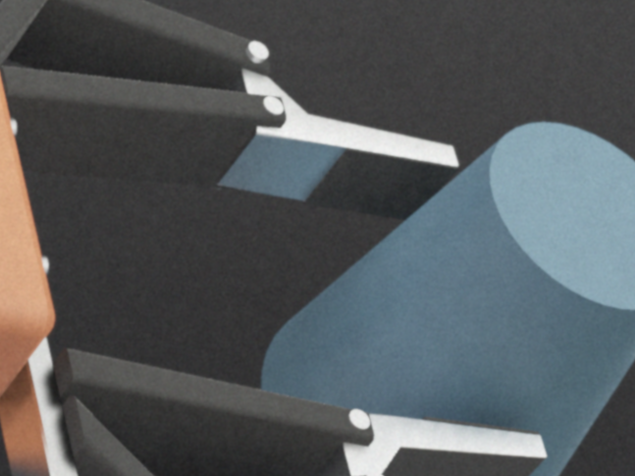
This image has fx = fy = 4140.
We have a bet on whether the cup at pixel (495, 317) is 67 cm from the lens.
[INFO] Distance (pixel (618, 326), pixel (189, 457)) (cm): 9.4
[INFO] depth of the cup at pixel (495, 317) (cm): 84.3
